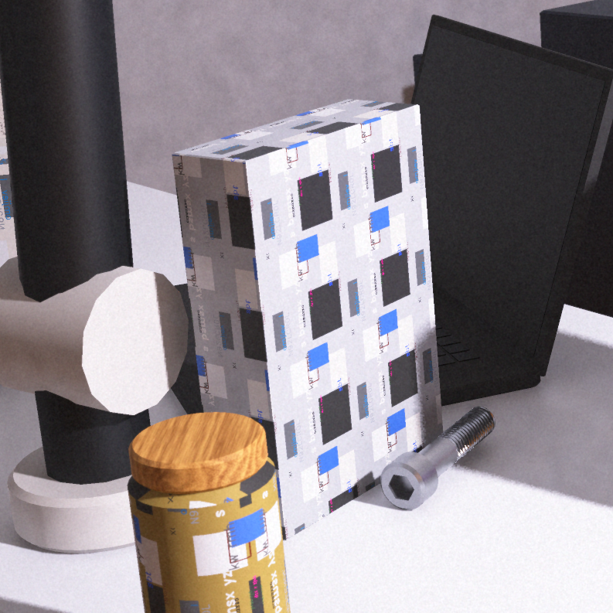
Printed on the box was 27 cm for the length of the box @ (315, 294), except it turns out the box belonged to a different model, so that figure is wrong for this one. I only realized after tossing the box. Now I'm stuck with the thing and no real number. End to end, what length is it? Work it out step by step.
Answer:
Depth ~ 96.6 cm
Endpoints: (294, 116), (340, 506)
Size in pixels = sqrt((340 - 294)**2 + (506 - 116)**2) = 393 px
Focal length ~ 1610 px
True size = depth * size in pixels / focal length = 96.6 * 393 / 1610 = 23.6 cm
